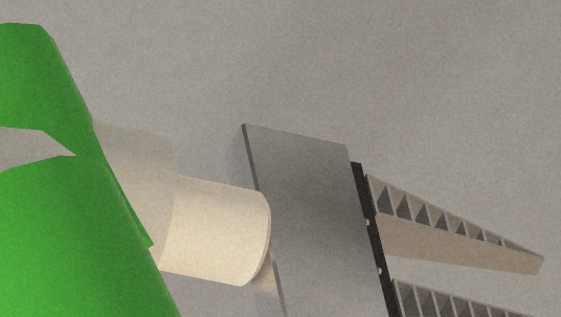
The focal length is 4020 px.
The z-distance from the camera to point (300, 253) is 1.85 m.
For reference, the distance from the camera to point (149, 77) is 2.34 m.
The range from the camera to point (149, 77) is 2.34 m.
